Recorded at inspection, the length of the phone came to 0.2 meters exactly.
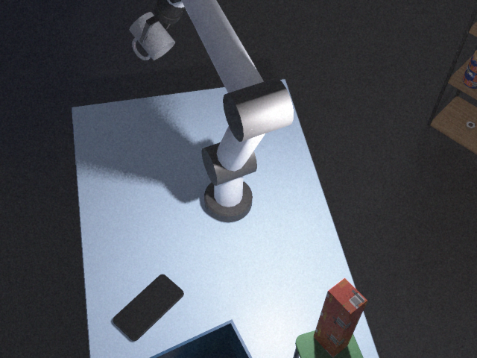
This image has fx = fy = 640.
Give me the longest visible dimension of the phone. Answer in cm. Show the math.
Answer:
Physical size = 20.0 cm, as given
Answer: 20.0 cm
